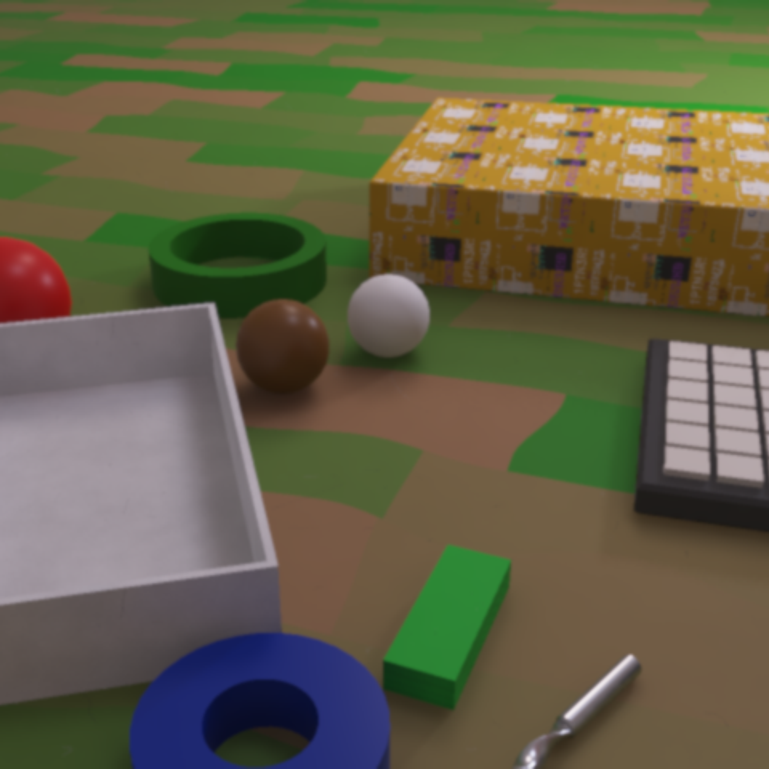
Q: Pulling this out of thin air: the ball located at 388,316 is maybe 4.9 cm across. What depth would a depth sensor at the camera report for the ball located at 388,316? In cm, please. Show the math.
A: Actual size ≈ 3.8 cm
Edges: (348, 316), (428, 316)
Apparent size = 428 - 348 = 80 px
Focal length ≈ 1060 px
Depth = focal length × actual size / apparent size = 1060 × 3.8 / 80 = 50.4 cm
